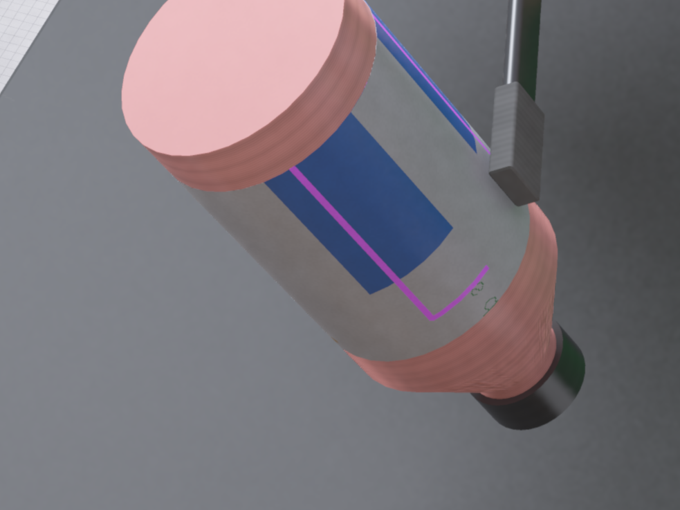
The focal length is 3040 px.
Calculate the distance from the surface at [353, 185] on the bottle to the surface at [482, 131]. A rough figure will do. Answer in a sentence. Measured point to point, the surface at [353, 185] on the bottle and the surface at [482, 131] are 35 cm apart.
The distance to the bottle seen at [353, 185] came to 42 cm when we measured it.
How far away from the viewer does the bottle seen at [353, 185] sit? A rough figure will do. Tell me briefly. The bottle seen at [353, 185] sits 42 cm from the camera.
